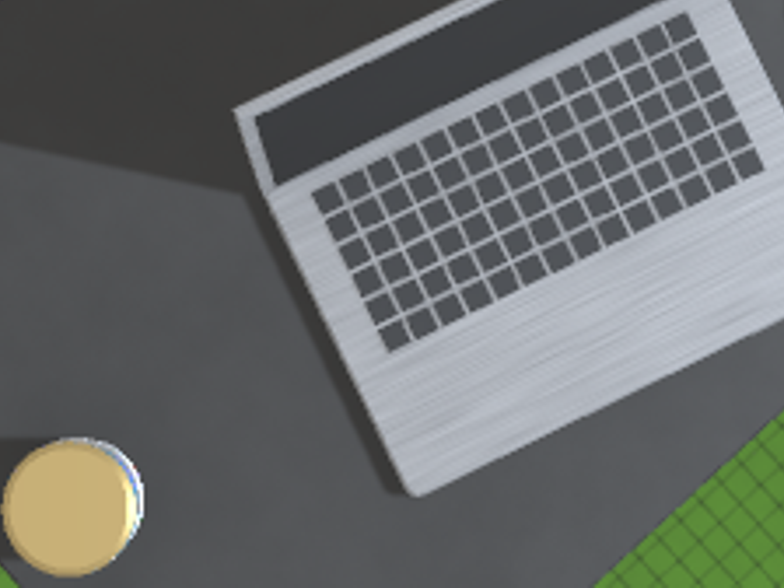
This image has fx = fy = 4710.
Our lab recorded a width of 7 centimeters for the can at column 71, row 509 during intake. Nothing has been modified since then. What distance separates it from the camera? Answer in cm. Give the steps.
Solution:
Physical size = 7.0 cm (your figure)
Opposite edges: (23, 555), (117, 461)
Size in the image = √((117 - 23)² + (555 - 461)²) = 133 px
Distance from the camera = focal length · physical size / size in the image = 4710 · 7.0 / 133 = 247.9 cm
